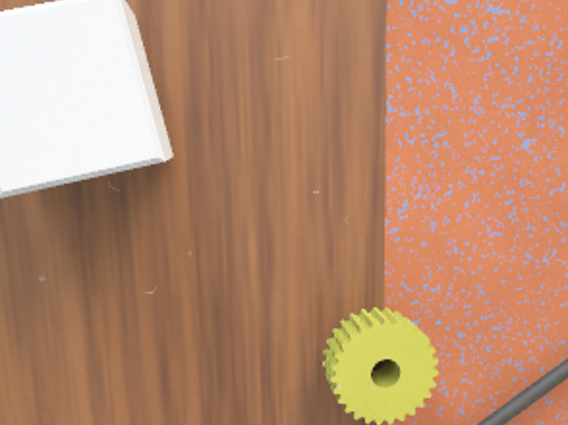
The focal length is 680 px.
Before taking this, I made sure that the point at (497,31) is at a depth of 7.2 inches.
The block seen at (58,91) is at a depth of 5.5 inches.
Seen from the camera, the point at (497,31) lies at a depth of 7.2 inches.
